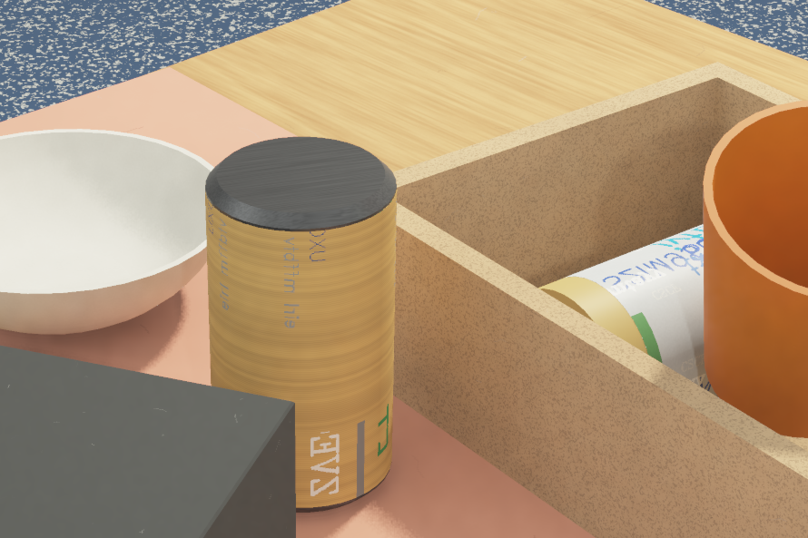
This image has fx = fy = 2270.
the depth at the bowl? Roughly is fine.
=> 39 inches
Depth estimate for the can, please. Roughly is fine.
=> 30 inches
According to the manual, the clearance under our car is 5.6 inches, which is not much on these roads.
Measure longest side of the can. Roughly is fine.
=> 5 inches
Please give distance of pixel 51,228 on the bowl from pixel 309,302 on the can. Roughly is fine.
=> 10 inches
